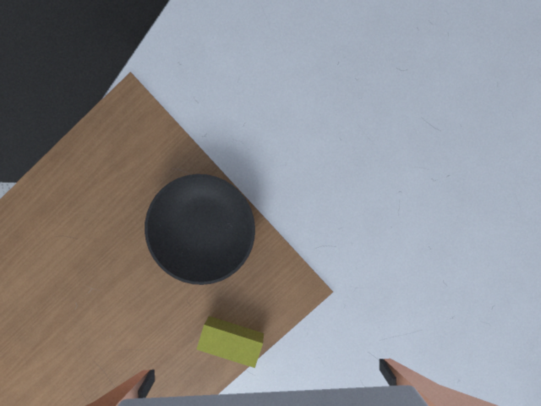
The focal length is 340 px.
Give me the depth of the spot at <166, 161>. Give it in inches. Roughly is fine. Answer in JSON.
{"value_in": 14}
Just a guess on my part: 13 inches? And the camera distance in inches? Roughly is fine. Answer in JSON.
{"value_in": 14}
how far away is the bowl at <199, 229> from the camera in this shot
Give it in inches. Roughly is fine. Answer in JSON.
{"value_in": 14}
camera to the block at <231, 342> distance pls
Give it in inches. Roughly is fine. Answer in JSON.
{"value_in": 13}
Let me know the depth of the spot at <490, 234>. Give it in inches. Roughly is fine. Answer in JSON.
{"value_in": 14}
